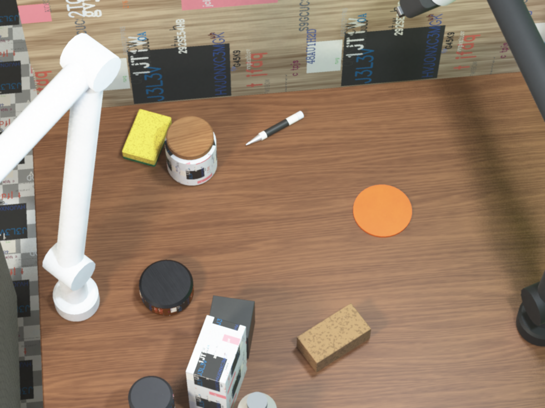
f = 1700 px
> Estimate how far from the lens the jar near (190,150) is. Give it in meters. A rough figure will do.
2.7 meters.
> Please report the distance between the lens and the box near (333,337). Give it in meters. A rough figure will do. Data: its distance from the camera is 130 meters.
It looks closer to 2.6 meters, so I'd double-check that 130 meters.
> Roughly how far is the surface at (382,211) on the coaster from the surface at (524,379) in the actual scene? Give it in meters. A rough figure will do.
0.4 meters.
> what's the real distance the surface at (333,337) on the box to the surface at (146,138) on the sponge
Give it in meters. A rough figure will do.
0.5 meters.
